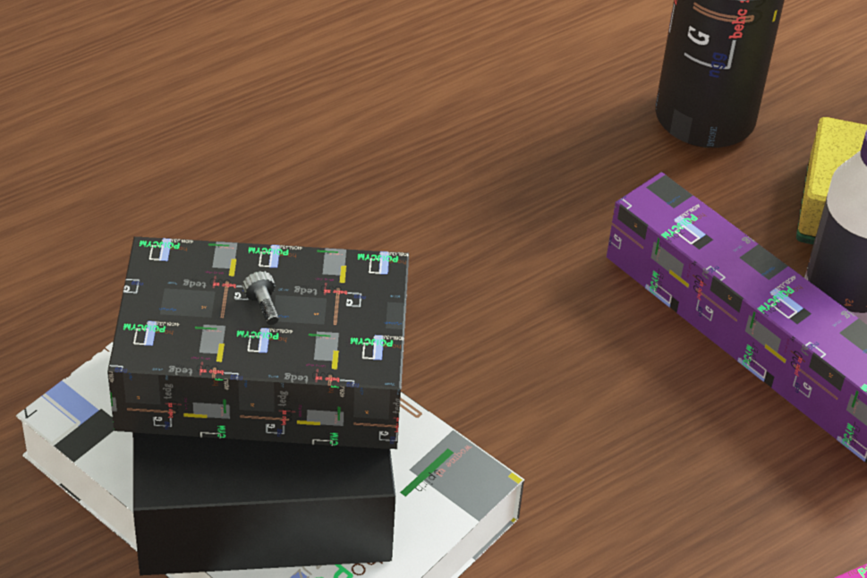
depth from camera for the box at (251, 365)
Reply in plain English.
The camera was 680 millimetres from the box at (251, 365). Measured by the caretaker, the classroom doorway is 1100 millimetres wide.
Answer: Based on your figure, 680 millimetres.
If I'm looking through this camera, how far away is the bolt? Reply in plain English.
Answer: That's 693 millimetres.
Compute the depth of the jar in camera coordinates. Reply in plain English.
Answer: It's 850 millimetres away.
